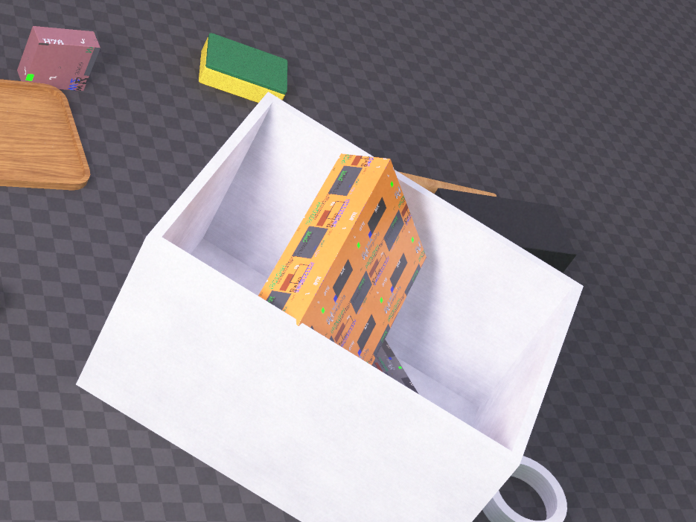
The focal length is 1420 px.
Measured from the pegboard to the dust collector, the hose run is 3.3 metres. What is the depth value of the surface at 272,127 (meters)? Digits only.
1.54
